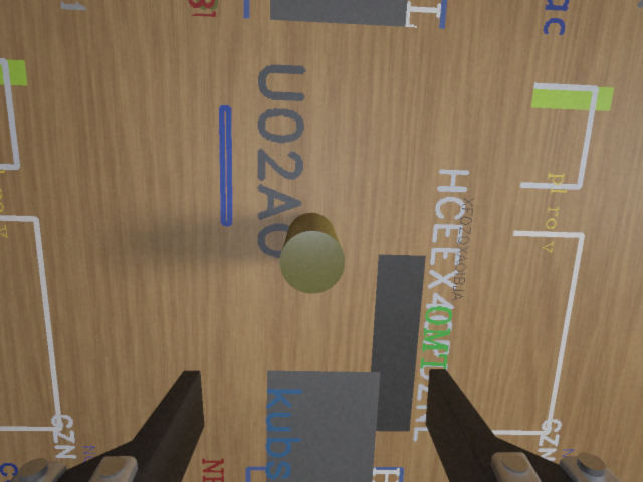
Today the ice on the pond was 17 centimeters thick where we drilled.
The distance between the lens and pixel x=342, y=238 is 25.8 centimeters.
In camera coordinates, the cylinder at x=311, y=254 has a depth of 18.7 centimeters.
